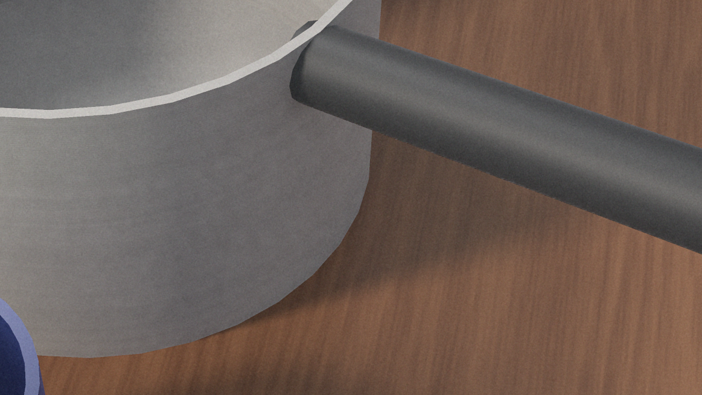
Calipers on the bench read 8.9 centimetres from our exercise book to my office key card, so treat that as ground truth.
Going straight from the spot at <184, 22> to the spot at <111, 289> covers 14.3 centimetres.
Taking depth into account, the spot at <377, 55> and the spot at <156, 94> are 14.5 centimetres apart.
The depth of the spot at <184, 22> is 55.1 centimetres.
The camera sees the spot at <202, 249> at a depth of 43.5 centimetres.
